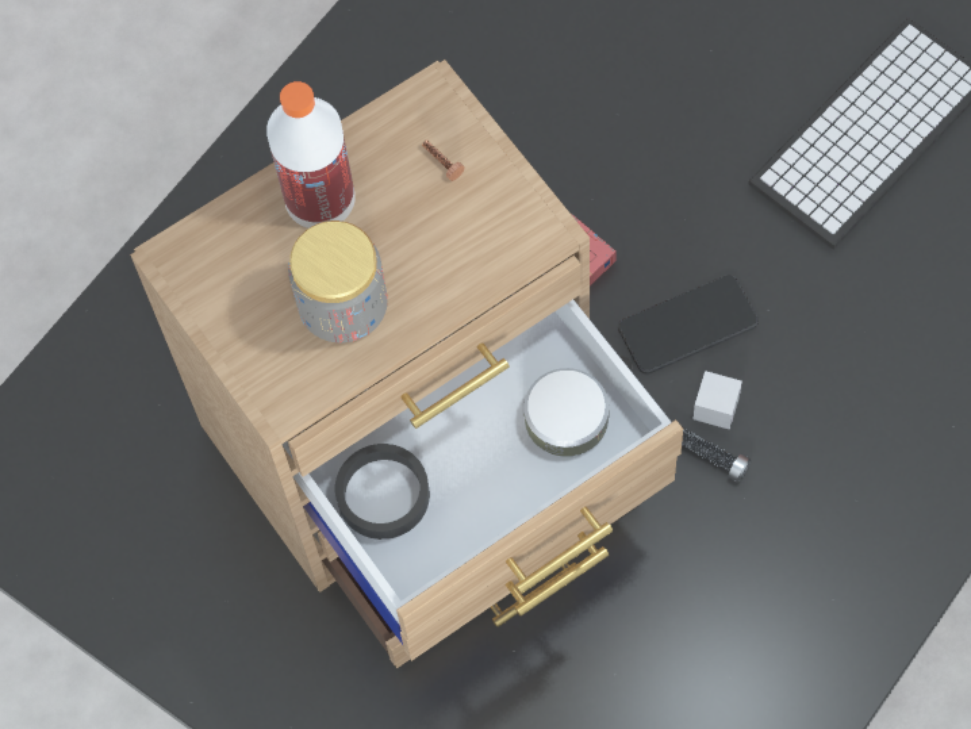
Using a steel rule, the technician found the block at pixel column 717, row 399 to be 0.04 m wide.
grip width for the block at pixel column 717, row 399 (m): 0.04
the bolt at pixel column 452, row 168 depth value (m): 1.93
